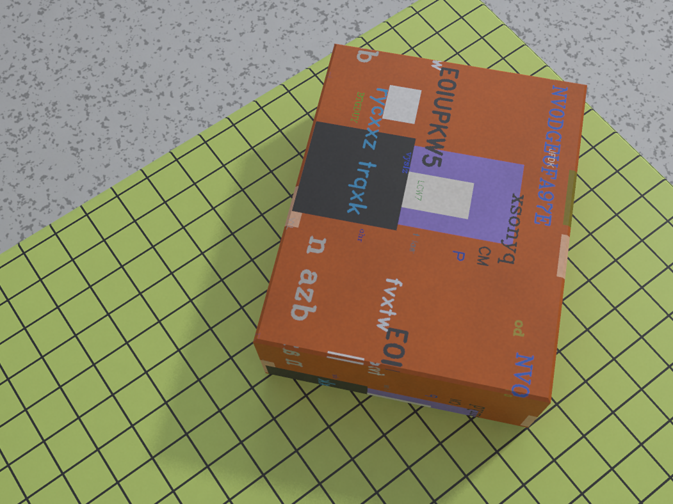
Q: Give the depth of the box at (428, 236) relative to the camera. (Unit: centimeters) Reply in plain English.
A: The distance from the camera to the box at (428, 236) is 18.9 centimetres.
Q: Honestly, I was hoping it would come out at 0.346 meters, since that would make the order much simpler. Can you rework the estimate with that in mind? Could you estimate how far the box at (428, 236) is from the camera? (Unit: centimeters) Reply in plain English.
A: The camera is separated from the box at (428, 236) by 18.9 centimetres.
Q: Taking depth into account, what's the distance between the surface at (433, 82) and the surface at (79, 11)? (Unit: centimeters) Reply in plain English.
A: A straight line from the surface at (433, 82) to the surface at (79, 11) would be 103.7 centimetres long.
